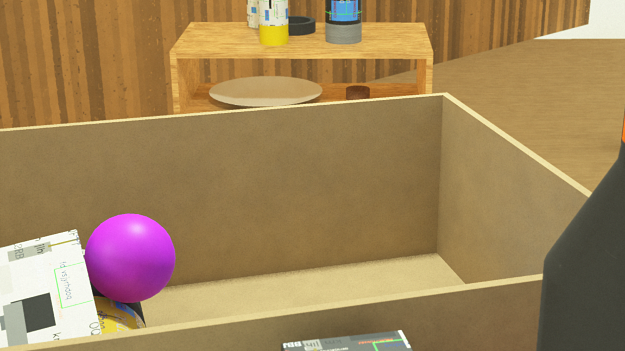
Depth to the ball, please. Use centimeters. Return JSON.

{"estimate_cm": 71.8}

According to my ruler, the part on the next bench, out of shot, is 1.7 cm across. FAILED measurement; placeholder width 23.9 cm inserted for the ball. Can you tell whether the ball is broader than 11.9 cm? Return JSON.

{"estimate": false}

